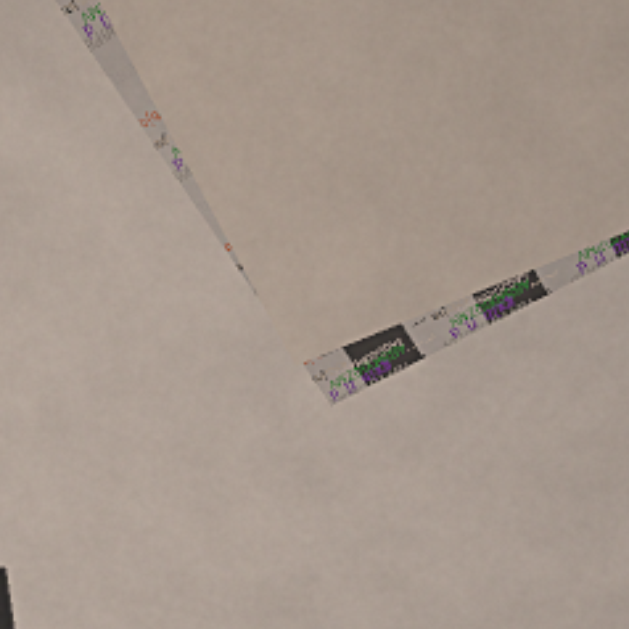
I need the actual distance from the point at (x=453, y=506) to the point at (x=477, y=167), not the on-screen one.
19.4 cm

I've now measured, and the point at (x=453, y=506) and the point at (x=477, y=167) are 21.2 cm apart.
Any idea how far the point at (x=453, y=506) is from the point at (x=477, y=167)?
21.2 cm

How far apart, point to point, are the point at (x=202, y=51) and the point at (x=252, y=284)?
12.9 cm

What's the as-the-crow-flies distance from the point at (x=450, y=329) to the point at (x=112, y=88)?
22.3 cm

